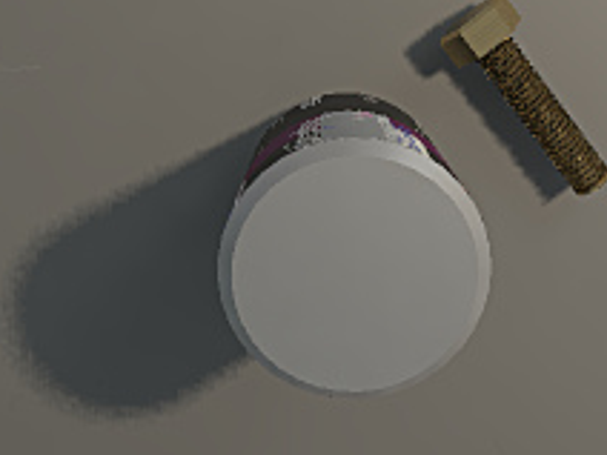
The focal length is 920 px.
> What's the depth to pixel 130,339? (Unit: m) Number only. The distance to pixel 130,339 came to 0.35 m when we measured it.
0.35
